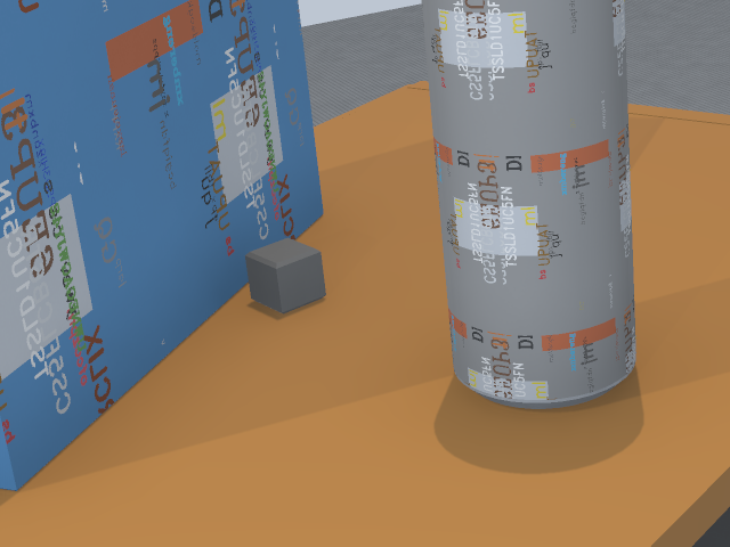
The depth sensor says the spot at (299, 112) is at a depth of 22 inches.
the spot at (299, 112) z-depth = 22 inches
